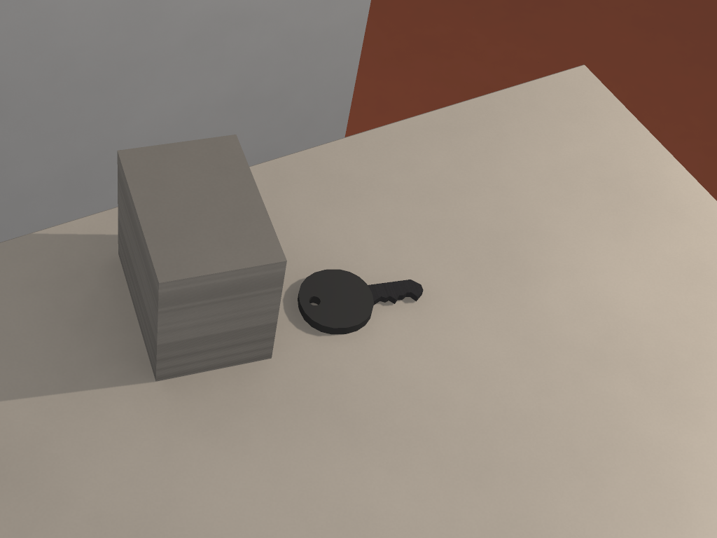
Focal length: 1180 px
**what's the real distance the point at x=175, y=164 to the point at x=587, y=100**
205 mm

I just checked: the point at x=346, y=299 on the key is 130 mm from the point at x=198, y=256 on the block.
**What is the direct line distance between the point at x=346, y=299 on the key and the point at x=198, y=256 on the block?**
130 mm

